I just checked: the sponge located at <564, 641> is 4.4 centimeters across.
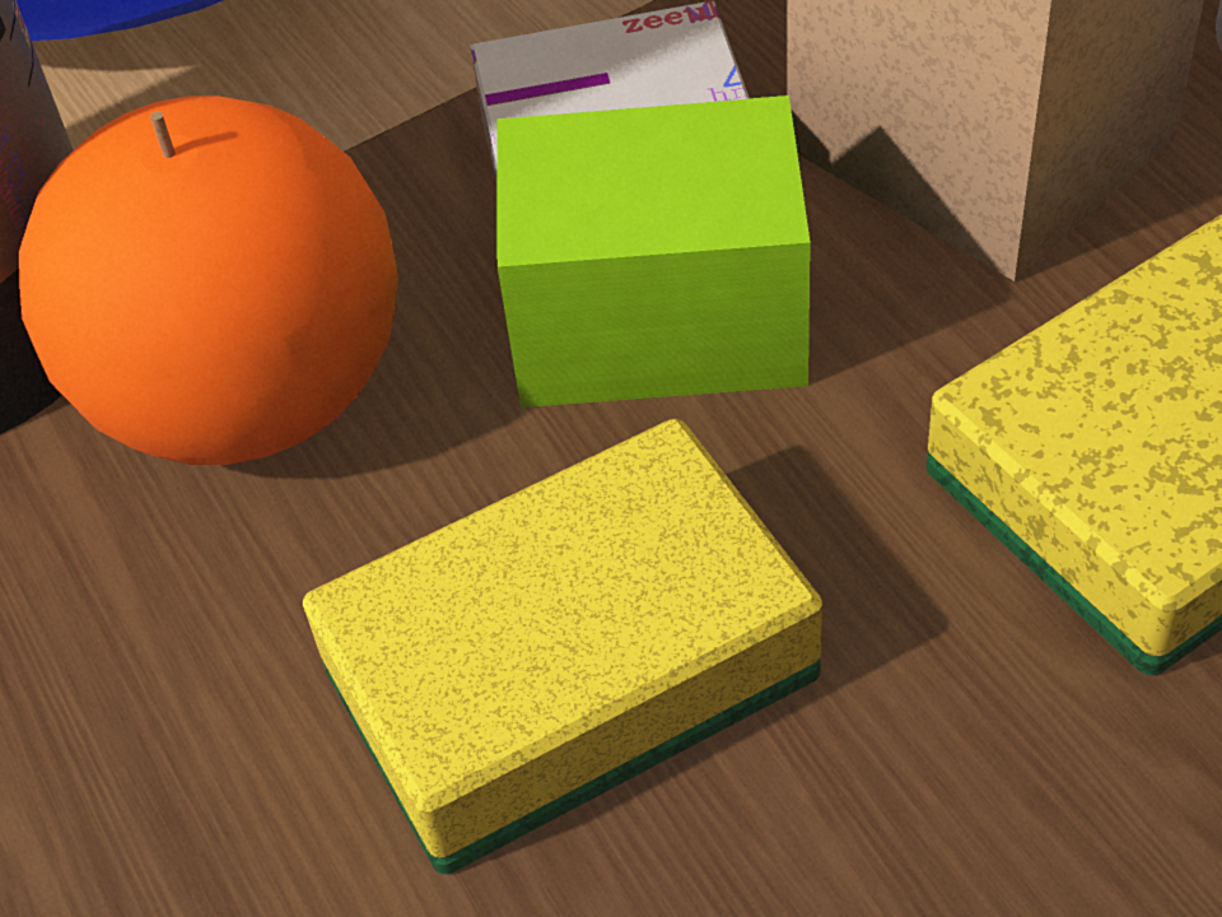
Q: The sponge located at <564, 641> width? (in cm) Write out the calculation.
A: Actual size = 4.4 cm (given)
So the width is 4.4 cm.
